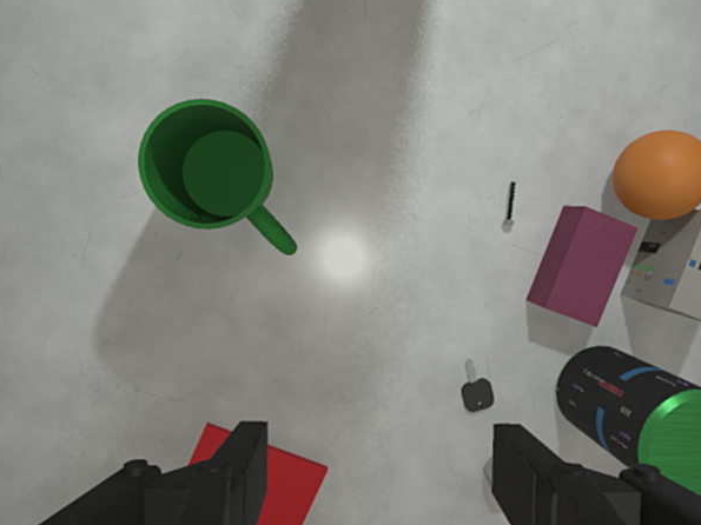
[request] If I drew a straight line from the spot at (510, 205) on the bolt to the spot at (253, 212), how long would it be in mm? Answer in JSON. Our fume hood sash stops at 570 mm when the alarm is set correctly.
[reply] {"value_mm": 213}
